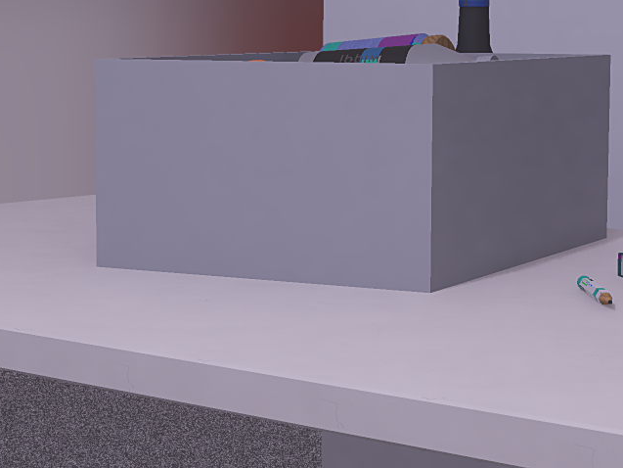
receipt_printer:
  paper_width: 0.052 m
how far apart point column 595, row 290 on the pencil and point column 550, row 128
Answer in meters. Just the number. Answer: 0.28
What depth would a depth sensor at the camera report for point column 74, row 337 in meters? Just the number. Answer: 1.21
